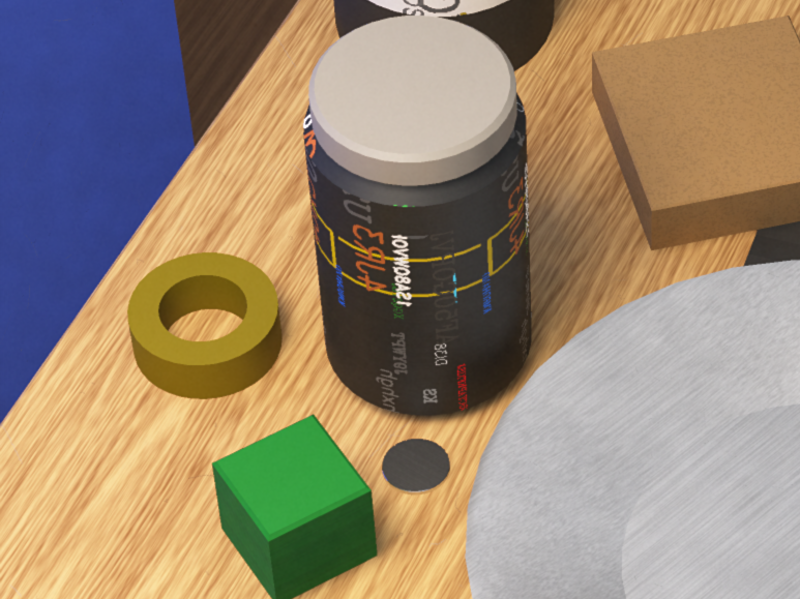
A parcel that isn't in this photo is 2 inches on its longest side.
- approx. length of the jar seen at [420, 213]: 5.7 inches
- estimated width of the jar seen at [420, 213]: 2.9 inches
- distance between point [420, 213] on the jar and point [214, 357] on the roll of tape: 4.8 inches
